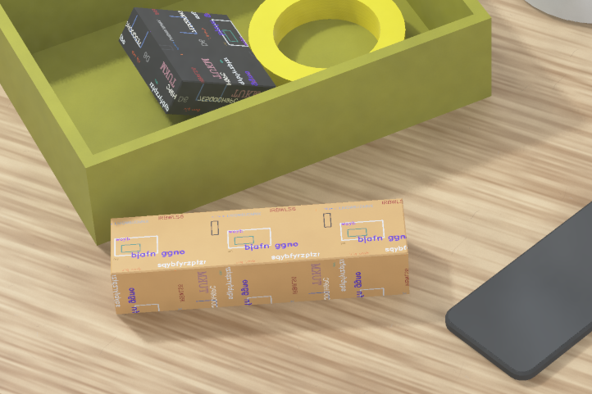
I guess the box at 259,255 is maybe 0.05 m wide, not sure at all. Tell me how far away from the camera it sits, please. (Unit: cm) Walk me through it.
Actual span: about 6.2 cm
Edges: (255, 209), (262, 303)
Apparent span = sqrt((262 - 255)^2 + (303 - 209)^2) = 94 px
Focal length: about 2880 px
Depth = focal length * actual span / apparent span = 2880 * 6.2 / 94 = 190.0 cm
